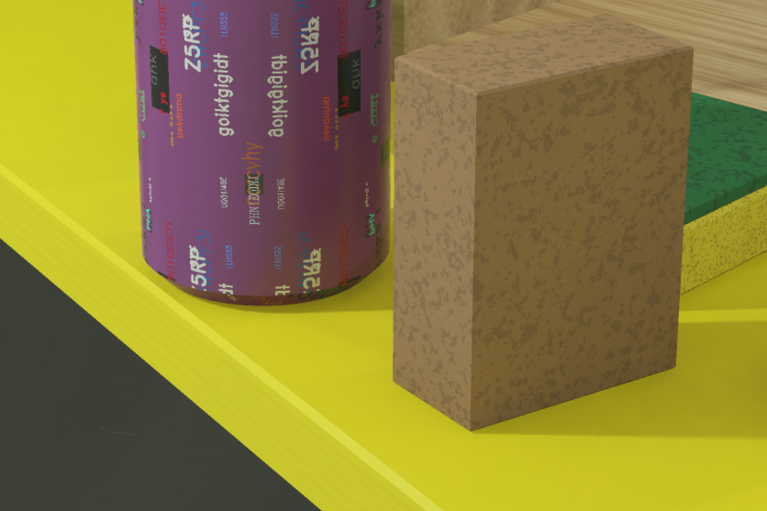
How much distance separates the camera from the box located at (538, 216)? 631 mm
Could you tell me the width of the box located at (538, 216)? 83 mm
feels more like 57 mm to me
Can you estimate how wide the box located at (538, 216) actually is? 83 mm
